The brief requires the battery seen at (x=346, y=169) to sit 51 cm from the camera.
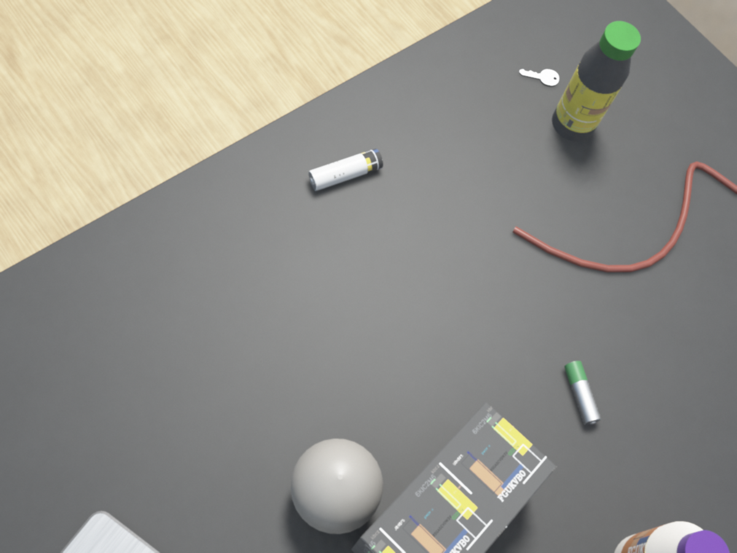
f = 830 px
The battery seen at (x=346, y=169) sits 73 cm from the camera.
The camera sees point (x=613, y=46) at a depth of 68 cm.
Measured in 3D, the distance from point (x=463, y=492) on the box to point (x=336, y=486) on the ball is 9 cm.
